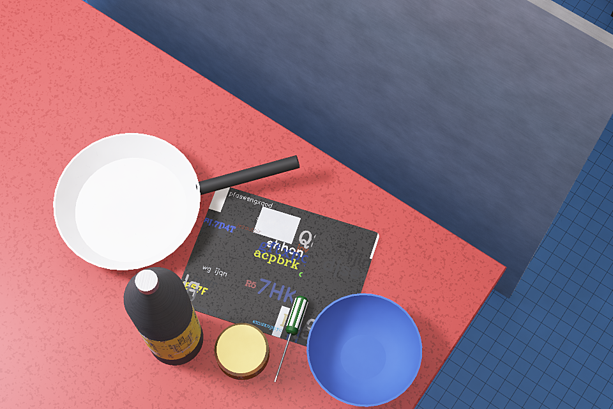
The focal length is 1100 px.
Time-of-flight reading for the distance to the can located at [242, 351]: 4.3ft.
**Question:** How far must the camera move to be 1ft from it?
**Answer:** 3.3ft.

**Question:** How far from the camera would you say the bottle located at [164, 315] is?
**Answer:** 3.8ft.

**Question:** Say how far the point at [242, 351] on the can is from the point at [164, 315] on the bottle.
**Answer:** 0.6ft.

